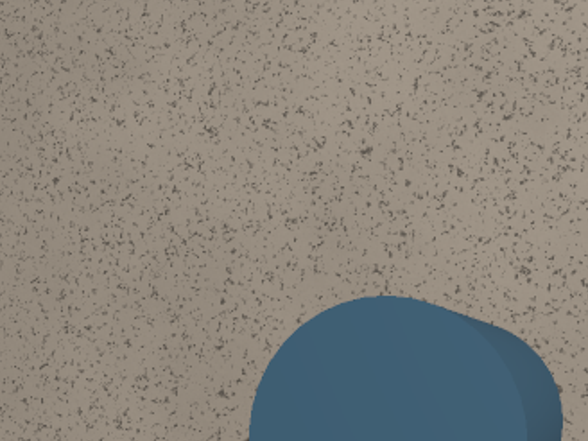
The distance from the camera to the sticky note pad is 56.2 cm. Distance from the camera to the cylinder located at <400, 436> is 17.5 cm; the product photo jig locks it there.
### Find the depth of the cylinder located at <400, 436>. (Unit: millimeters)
175 millimeters

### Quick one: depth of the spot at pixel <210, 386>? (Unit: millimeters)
281 millimeters

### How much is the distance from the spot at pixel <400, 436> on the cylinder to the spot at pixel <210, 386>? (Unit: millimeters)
115 millimeters

